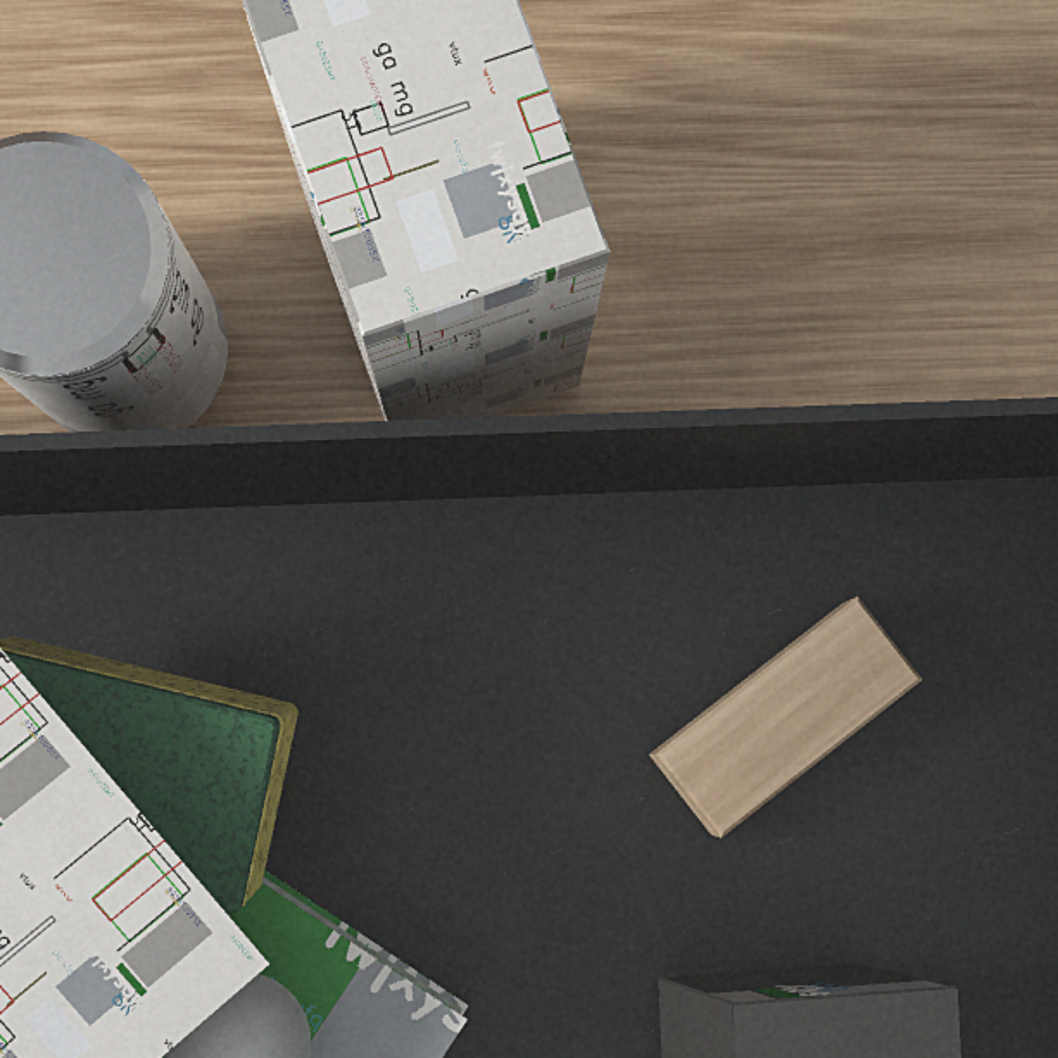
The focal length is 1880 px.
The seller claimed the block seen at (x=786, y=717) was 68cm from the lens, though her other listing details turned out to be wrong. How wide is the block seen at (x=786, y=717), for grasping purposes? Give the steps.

Distance ≈ 58.9 cm
Opposite edges: (752, 675), (818, 759)
Size in the image = √((818 − 752)² + (759 − 675)²) = 107 px
True size = distance × size in the image ÷ focal length = 58.9 × 107 ÷ 1880 = 3.4 cm
